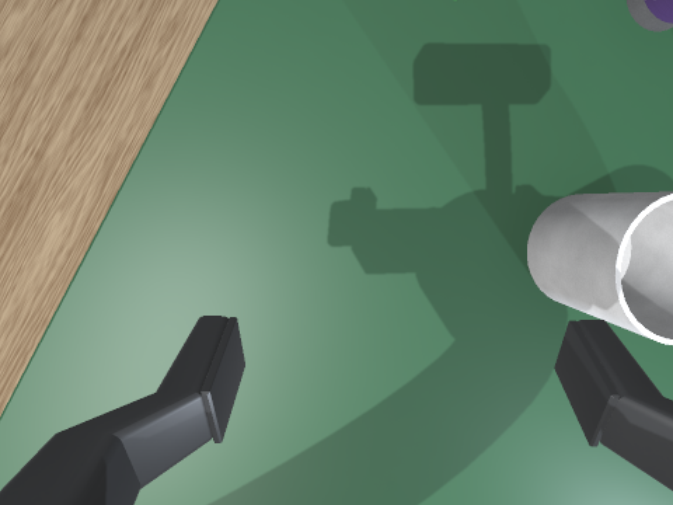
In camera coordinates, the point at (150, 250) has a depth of 298 millimetres.
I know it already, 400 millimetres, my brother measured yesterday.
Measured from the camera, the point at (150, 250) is 400 millimetres away.
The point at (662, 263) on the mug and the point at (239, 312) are 378 millimetres apart.
